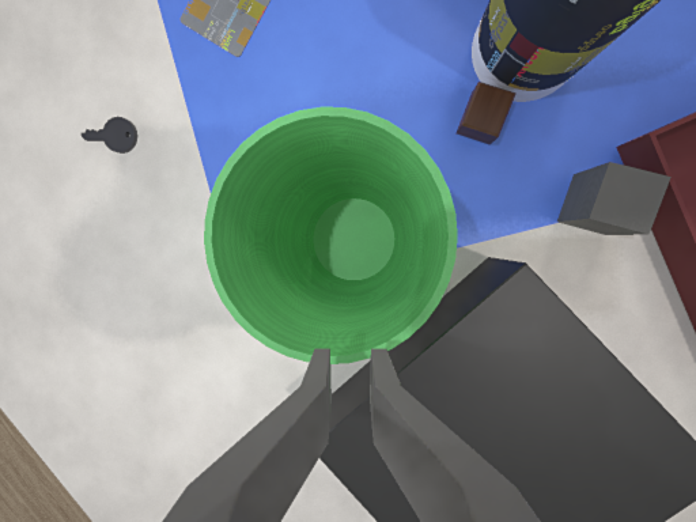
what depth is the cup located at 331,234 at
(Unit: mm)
220 mm
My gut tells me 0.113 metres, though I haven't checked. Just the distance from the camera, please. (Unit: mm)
220 mm
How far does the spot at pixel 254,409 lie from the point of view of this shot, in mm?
241 mm
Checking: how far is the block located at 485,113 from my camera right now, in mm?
190 mm
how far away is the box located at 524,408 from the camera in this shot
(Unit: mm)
162 mm
